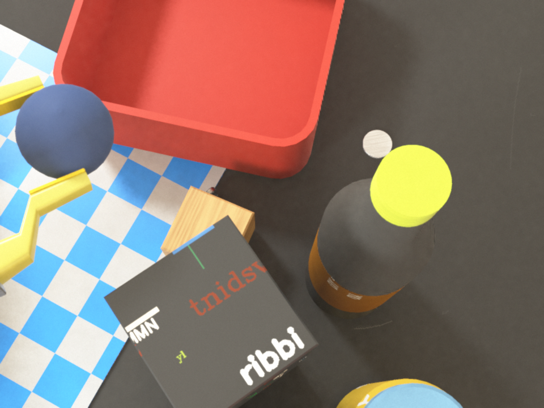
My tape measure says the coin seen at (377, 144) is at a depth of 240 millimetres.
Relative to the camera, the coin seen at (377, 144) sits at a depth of 240 millimetres.
